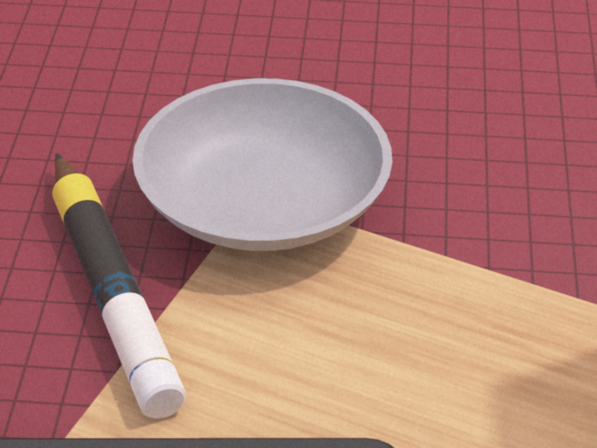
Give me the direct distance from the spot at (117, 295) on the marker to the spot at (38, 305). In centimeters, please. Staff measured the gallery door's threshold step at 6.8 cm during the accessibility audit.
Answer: Approximately 3.1 cm
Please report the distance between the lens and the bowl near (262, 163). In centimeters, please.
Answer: Approximately 49.1 cm
